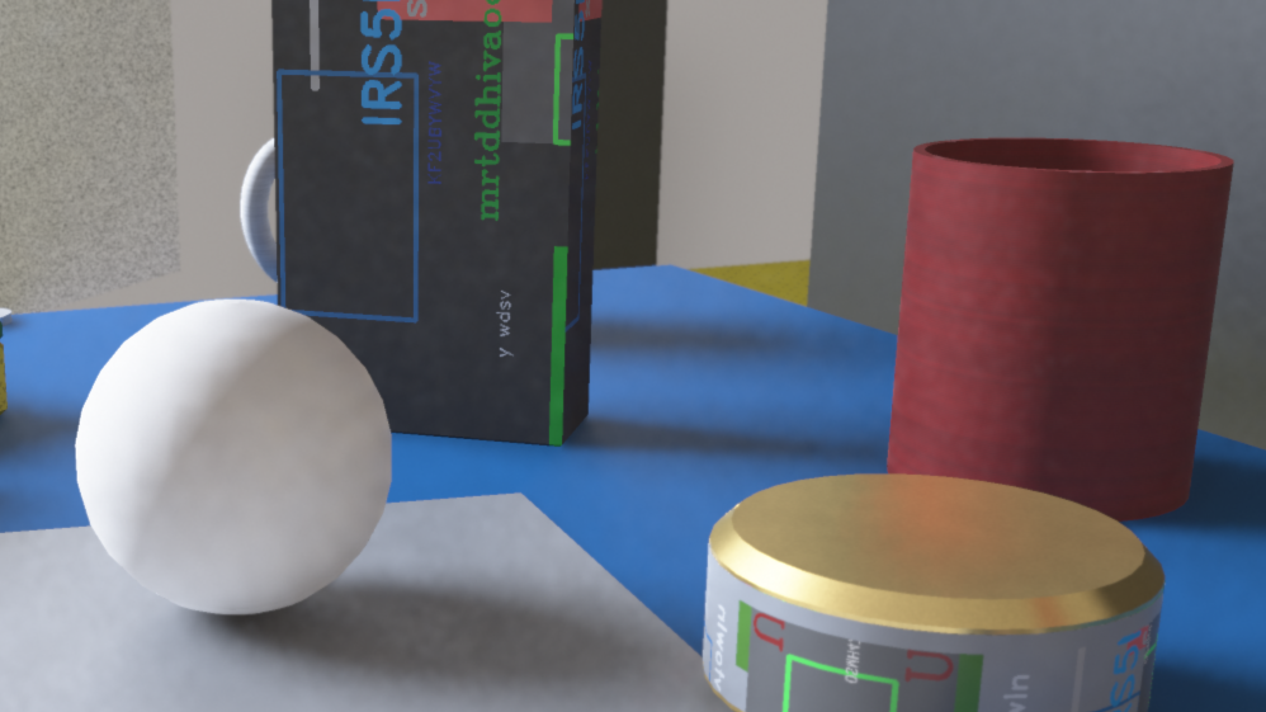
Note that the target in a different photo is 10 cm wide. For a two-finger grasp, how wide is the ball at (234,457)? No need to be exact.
7 cm.
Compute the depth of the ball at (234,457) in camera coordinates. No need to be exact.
37 cm.
